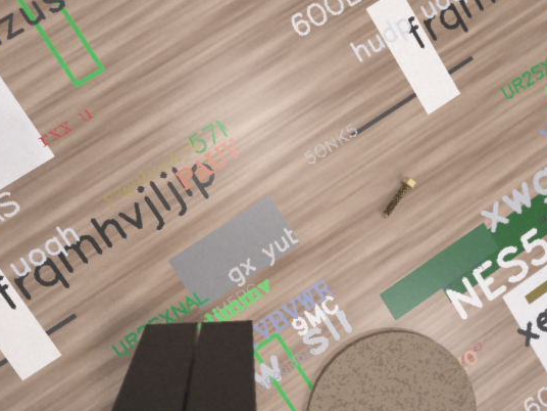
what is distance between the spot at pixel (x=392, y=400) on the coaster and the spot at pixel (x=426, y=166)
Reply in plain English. A string stretched from the spot at pixel (x=392, y=400) on the coaster to the spot at pixel (x=426, y=166) would measure 12.5 cm.
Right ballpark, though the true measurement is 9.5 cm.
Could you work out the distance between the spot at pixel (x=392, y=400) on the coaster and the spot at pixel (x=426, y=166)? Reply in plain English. The distance from the spot at pixel (x=392, y=400) on the coaster to the spot at pixel (x=426, y=166) is 9.5 cm.
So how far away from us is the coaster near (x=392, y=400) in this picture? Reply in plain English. The camera sees the coaster near (x=392, y=400) at a depth of 16.9 cm.
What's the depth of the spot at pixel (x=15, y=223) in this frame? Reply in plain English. Relative to the camera, the spot at pixel (x=15, y=223) sits at a depth of 15.1 cm.
